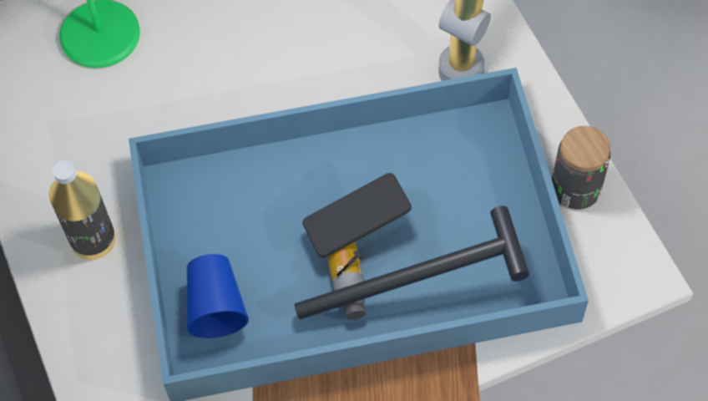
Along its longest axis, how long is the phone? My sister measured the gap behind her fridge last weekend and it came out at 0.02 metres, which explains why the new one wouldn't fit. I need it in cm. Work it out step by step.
Distance ~ 201.3 cm
Endpoints: (310, 239), (402, 190)
Apparent span = sqrt((402 - 310)**2 + (239 - 190)**2) = 104 px
Focal length ~ 1380 px
Physical span = distance * apparent span / focal length = 201.3 * 104 / 1380 = 15.2 cm
